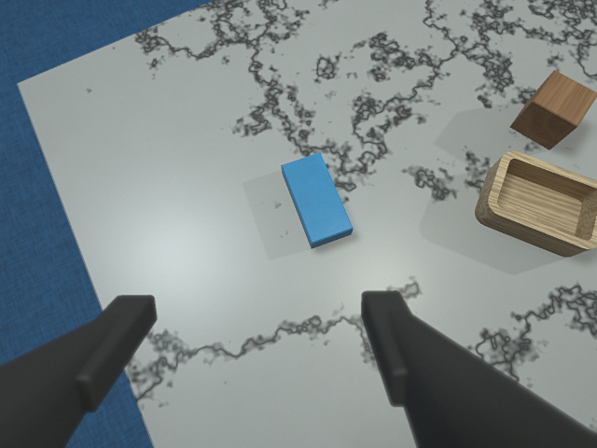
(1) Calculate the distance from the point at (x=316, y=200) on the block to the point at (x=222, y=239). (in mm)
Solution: 91 mm
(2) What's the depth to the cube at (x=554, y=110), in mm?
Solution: 334 mm
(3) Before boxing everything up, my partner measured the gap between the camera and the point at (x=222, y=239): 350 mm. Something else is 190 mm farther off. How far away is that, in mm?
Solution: 540 mm
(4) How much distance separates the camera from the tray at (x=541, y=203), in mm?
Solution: 351 mm
